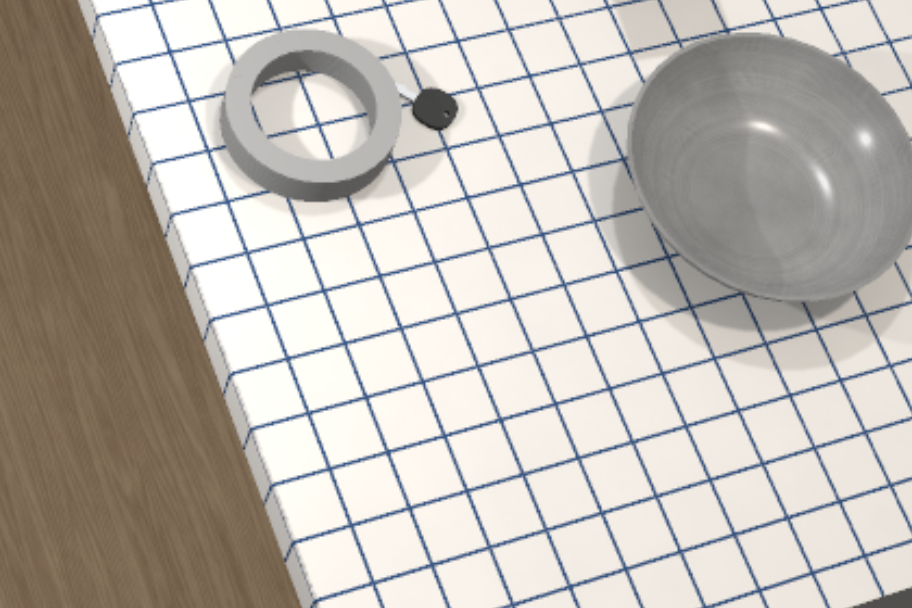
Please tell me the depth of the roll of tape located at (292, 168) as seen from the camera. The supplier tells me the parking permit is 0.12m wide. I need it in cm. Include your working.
Physical size ≈ 10.4 cm
Endpoints: (227, 87), (394, 143)
Size in the image = √((394 - 227)² + (143 - 87)²) = 176 px
Focal length ≈ 2660 px
Distance = focal length · physical size / size in the image = 2660 · 10.4 / 176 = 157.2 cm
